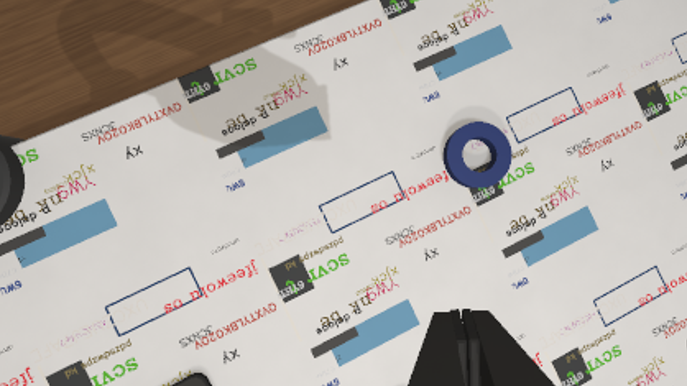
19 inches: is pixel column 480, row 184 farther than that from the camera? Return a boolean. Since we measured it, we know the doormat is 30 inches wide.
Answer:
False
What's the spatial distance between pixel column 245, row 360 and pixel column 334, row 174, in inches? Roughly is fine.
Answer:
A straight line from pixel column 245, row 360 to pixel column 334, row 174 would be 7 inches long.
